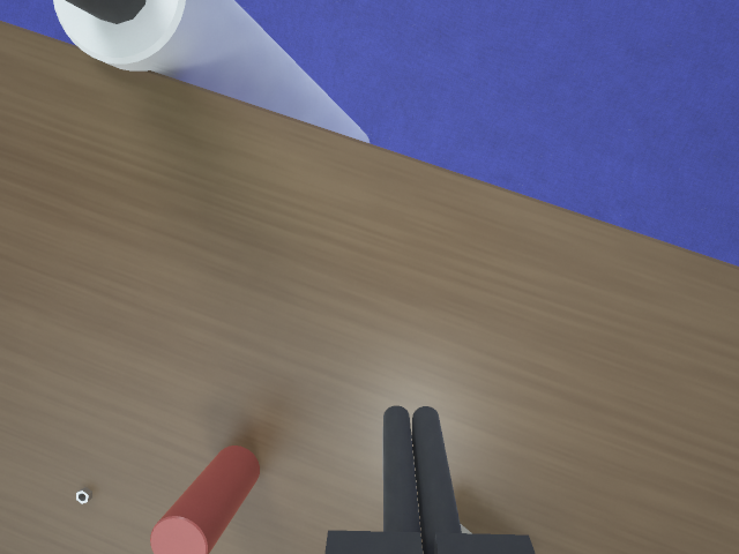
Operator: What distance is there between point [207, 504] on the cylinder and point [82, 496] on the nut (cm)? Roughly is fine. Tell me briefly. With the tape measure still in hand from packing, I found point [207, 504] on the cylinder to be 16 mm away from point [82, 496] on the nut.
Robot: 16 mm can't be right. It looks like about 16 cm.
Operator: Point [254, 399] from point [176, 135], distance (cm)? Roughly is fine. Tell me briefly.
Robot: Somewhere around 19 cm.
